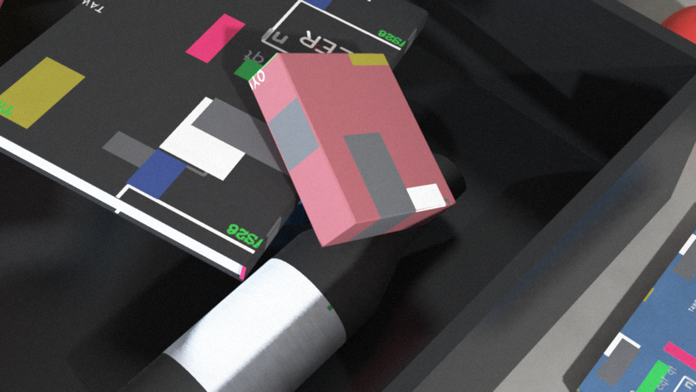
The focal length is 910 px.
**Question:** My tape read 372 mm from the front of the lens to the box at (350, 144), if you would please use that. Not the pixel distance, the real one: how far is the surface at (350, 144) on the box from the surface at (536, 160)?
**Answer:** Approx. 153 mm.

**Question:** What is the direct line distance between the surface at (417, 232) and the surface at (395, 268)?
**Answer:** Approx. 22 mm.

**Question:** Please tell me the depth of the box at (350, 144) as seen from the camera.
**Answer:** 372 mm.

